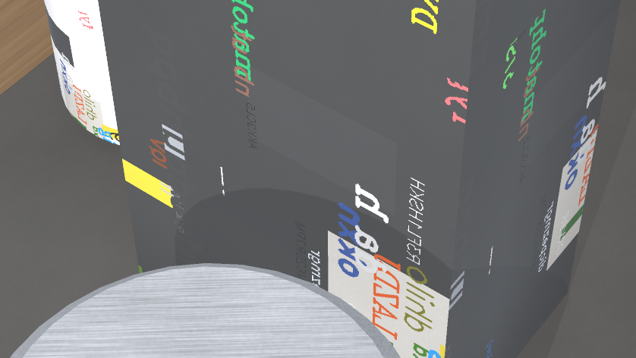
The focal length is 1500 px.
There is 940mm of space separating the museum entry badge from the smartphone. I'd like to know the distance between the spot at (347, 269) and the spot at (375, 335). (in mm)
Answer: 80mm
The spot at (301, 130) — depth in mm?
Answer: 312mm
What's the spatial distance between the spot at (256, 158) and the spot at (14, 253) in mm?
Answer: 107mm
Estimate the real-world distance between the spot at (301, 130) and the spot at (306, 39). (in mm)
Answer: 27mm
